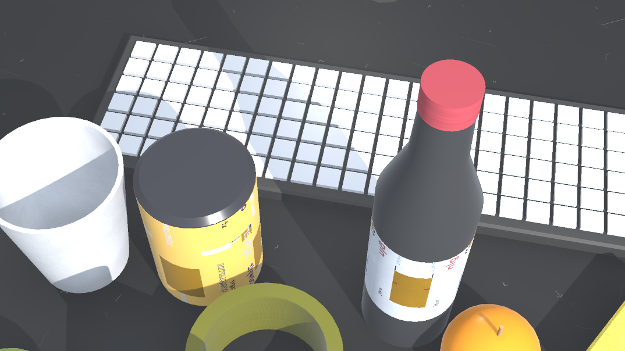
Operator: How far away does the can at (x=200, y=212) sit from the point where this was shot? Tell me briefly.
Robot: The camera is 0.5 metres from the can at (x=200, y=212).
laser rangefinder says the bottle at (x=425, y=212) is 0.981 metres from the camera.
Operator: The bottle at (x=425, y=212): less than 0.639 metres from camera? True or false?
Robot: False.
